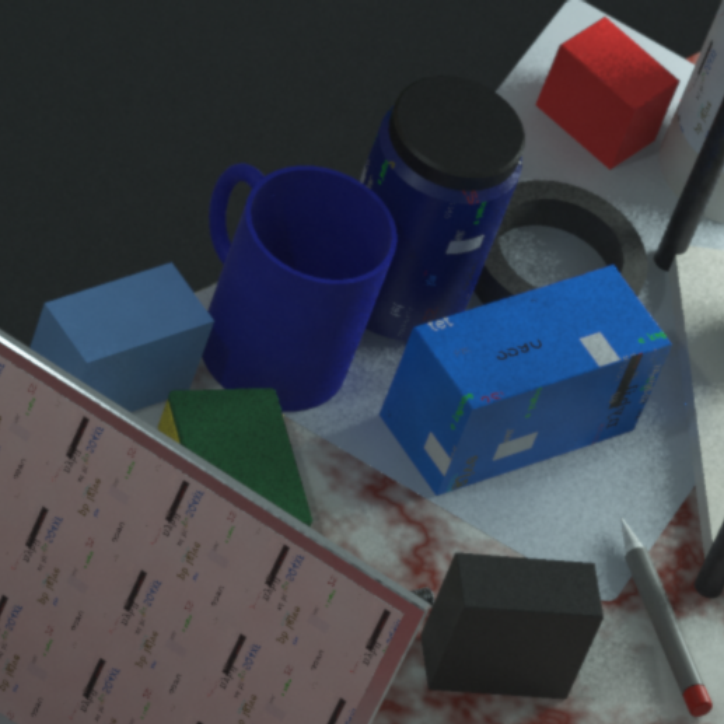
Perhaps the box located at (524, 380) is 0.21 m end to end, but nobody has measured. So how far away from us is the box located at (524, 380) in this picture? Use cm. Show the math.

Physical span ≈ 16.4 cm
Opposite edges: (387, 424), (662, 333)
Apparent span = √((662 - 387)² + (424 - 333)²) = 290 px
Focal length ≈ 6030 px
Depth = focal length × physical span / apparent span = 6030 × 16.4 / 290 = 341.0 cm
